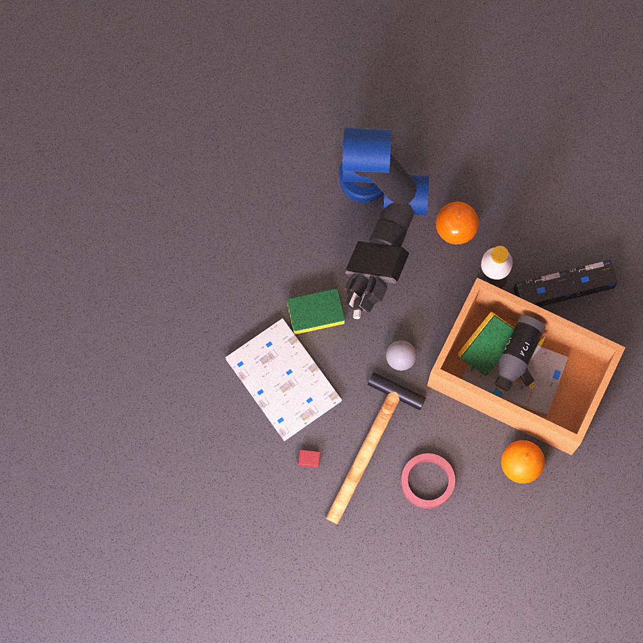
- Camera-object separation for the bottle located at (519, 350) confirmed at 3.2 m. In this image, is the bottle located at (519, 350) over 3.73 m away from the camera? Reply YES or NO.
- NO
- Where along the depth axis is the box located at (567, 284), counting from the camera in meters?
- 3.32 m.
